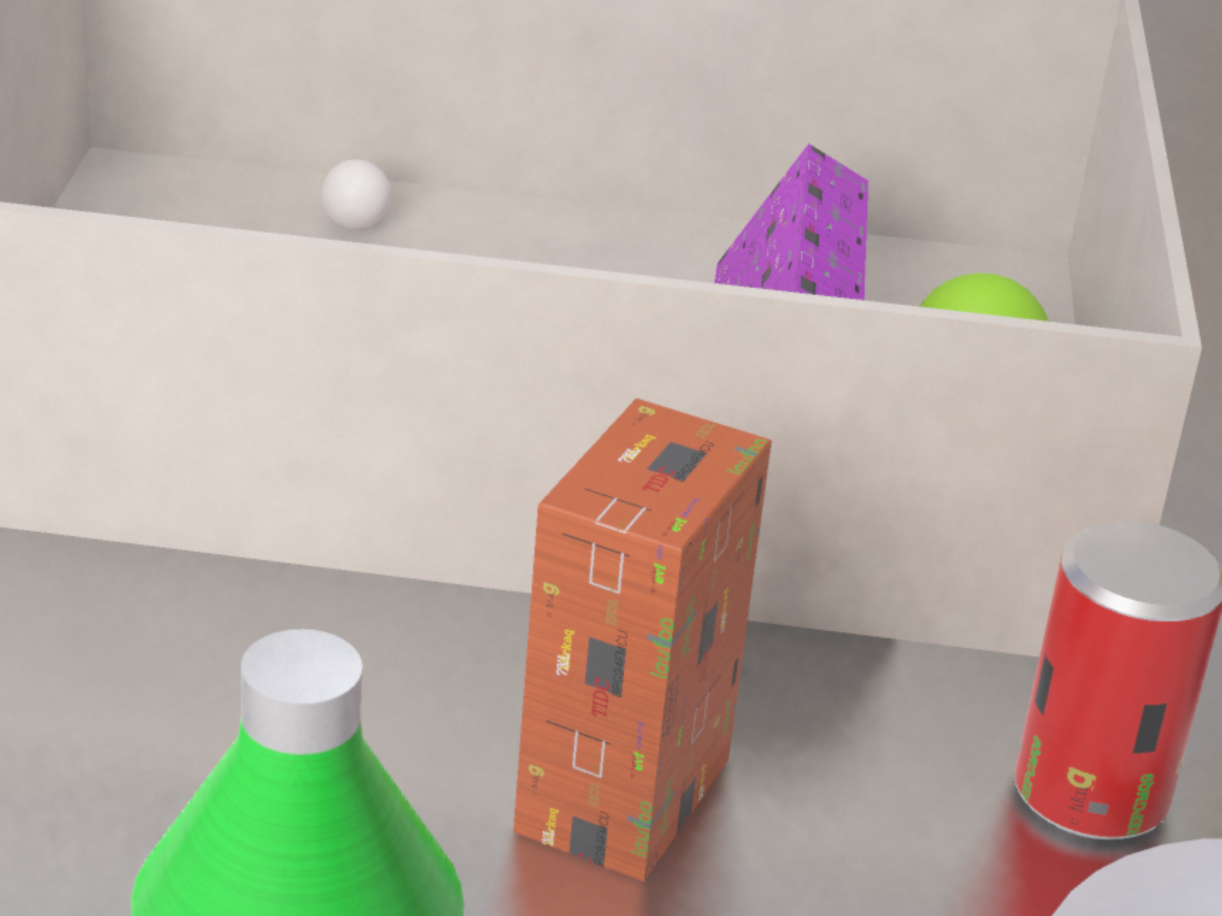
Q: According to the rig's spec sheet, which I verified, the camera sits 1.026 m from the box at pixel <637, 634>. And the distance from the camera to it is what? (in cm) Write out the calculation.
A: Distance ~ 102.6 cm (given)
Answer: 102.6 cm
